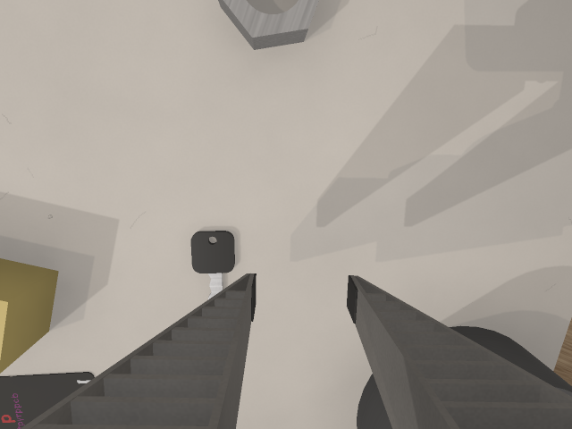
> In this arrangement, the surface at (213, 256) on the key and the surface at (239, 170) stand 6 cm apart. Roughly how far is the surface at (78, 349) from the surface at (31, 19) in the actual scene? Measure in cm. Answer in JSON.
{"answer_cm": 21.3}
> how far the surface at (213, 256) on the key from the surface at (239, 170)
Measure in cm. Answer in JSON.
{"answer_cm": 6}
